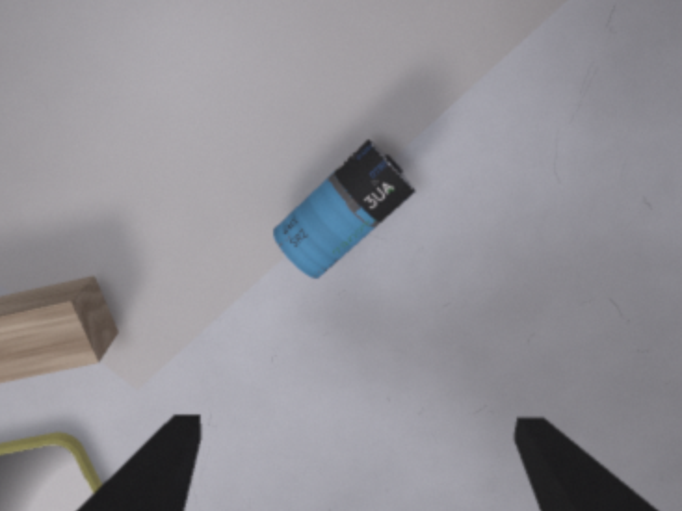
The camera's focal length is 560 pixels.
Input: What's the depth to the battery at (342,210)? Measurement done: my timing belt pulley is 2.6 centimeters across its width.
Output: roughly 19.9 centimeters
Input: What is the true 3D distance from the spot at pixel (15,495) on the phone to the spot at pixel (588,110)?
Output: roughly 30.8 centimeters
